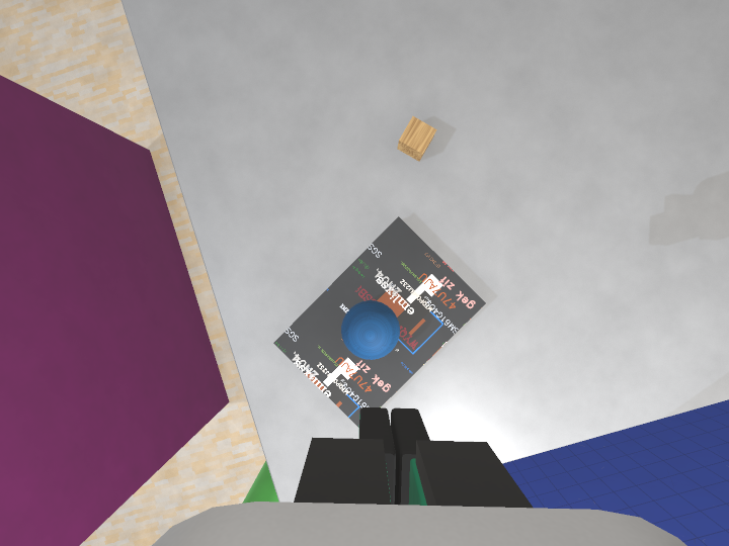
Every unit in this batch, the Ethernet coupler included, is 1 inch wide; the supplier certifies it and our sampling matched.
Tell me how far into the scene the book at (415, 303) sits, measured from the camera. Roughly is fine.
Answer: 15 inches
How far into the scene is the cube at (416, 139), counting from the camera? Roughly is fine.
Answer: 14 inches
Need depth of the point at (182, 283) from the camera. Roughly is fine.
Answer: 40 inches
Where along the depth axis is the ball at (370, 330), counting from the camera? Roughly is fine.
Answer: 13 inches
